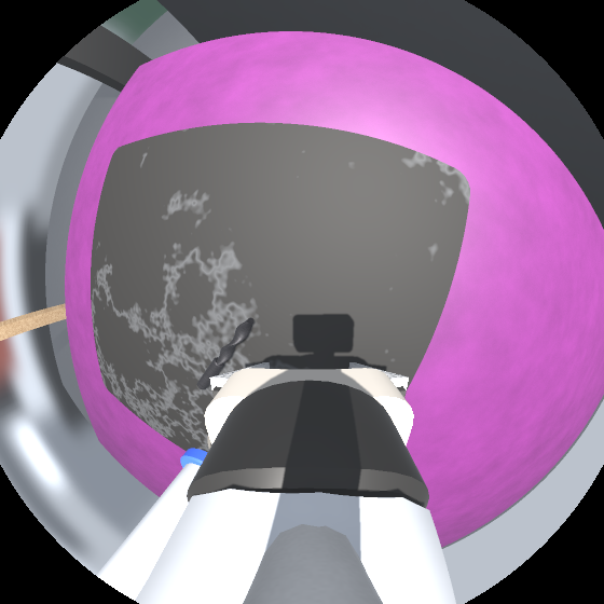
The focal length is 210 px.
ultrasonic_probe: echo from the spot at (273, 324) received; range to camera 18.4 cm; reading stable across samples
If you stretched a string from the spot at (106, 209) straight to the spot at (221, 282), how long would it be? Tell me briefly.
The straight-line distance between the spot at (106, 209) and the spot at (221, 282) is 25.9 cm.
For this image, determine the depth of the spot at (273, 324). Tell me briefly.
Along the camera's viewing axis, the spot at (273, 324) is 18.4 cm out.
